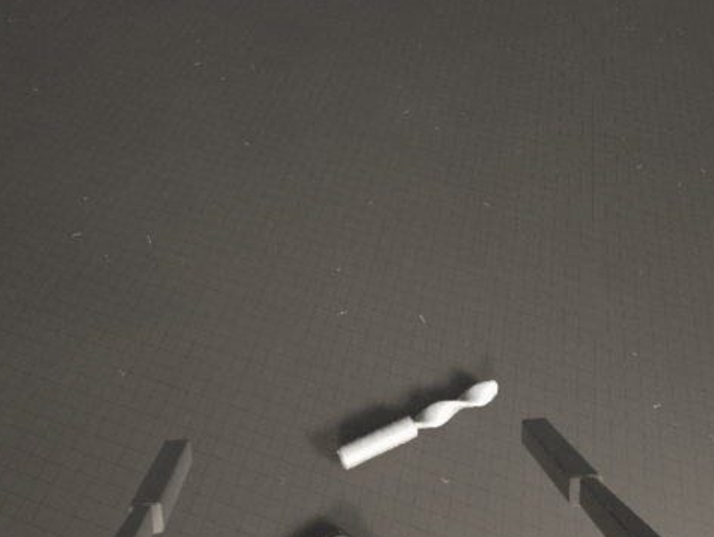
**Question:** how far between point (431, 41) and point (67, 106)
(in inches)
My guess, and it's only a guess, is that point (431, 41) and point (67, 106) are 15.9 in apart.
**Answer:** The straight-line distance between point (431, 41) and point (67, 106) is 12.3 in.

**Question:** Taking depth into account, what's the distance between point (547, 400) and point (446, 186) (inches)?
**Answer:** A string stretched from point (547, 400) to point (446, 186) would measure 6 in.

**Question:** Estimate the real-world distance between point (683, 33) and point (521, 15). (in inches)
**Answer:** Straight-line distance, point (683, 33) to point (521, 15): 5.9 in.

